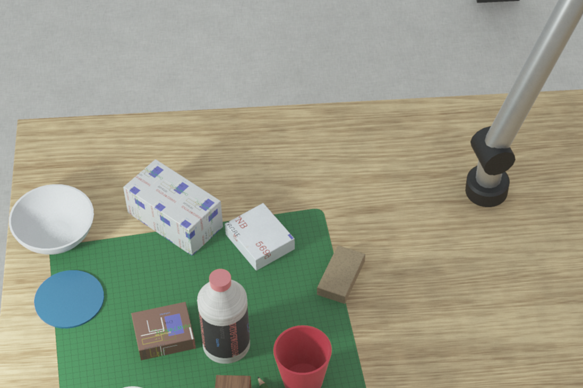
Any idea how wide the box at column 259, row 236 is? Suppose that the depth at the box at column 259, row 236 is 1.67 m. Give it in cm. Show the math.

Depth = 167.0 cm (from the question)
Opposite edges: (240, 252), (278, 220)
Size in the image = √((278 - 240)² + (252 - 220)²) = 50 px
Focal length ≈ 1340 px
Real size = depth · size in the image / focal length = 167.0 · 50 / 1340 = 6.2 cm
